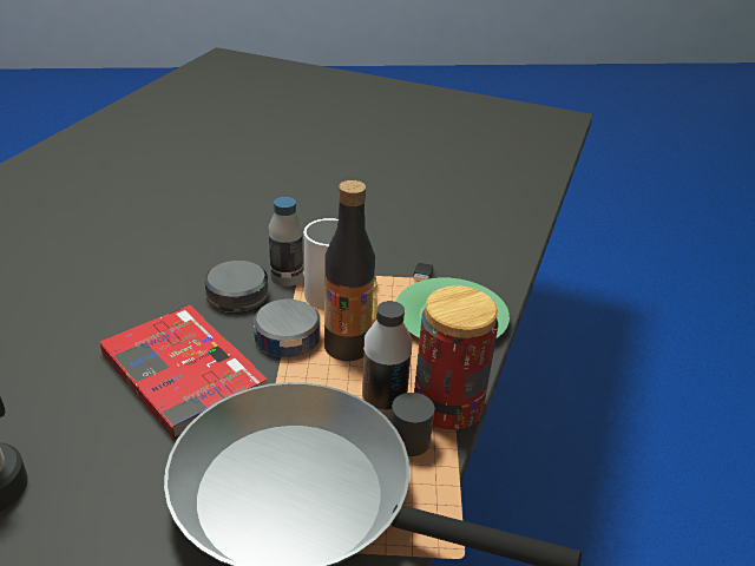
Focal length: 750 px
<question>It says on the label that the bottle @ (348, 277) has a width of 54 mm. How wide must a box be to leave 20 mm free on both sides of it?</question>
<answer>94 mm</answer>
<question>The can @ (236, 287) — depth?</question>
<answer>930 mm</answer>
